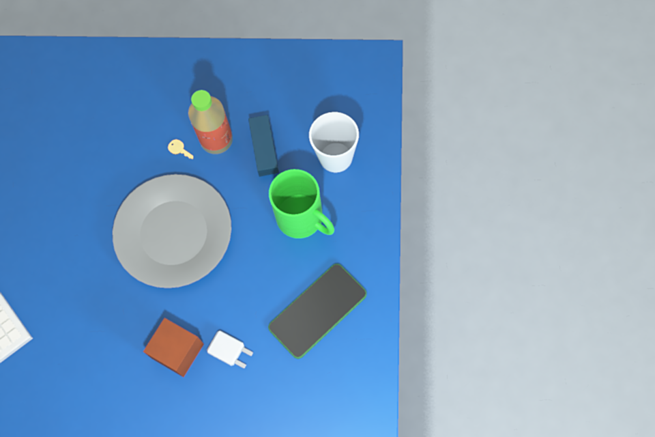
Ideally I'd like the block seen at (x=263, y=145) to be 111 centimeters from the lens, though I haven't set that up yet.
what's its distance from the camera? approximately 153 centimeters
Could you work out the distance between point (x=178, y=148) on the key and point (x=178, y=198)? approximately 9 centimeters
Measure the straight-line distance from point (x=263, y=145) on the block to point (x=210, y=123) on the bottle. approximately 11 centimeters
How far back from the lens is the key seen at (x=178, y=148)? approximately 156 centimeters
